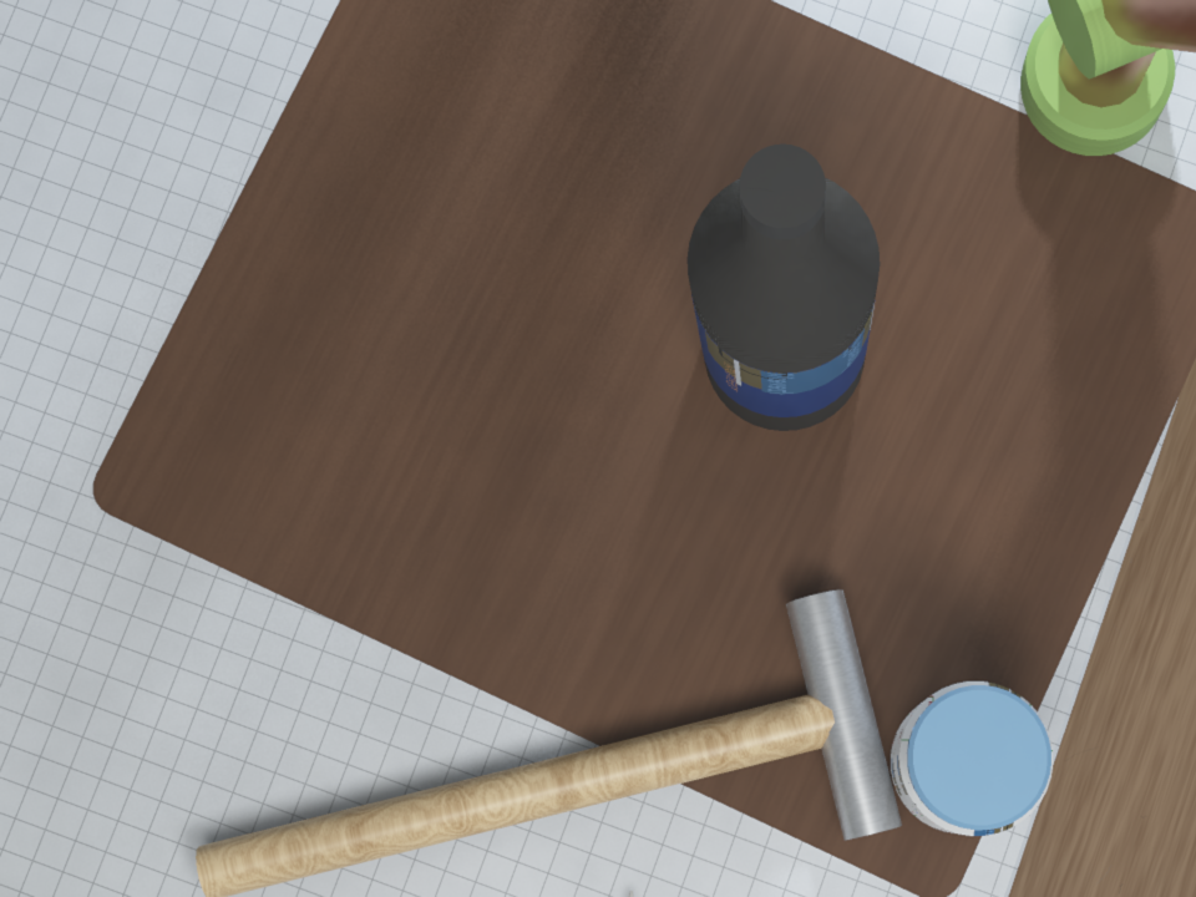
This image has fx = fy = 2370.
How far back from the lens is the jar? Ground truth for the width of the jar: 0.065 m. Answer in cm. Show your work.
Actual size ≈ 6.5 cm (as stated)
Opposite edges: (891, 758), (1052, 758)
Size in pixels = 1052 - 891 = 161 px
Distance = focal length · actual size / size in pixels = 2370 · 6.5 / 161 = 95.7 cm
